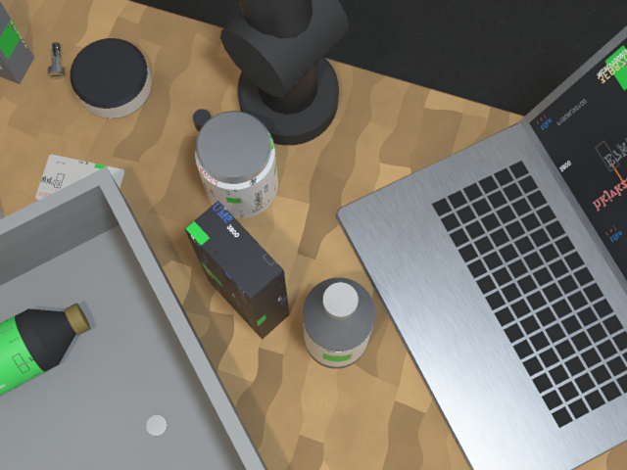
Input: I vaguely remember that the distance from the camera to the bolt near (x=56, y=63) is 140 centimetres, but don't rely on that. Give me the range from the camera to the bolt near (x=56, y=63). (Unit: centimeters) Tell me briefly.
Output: About 102.7 centimetres from the camera.
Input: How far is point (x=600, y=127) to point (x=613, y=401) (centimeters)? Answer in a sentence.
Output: It's about 27.6 centimetres.
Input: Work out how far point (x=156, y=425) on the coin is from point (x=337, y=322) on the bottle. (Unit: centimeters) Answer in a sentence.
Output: I'd say 24.2 centimetres.
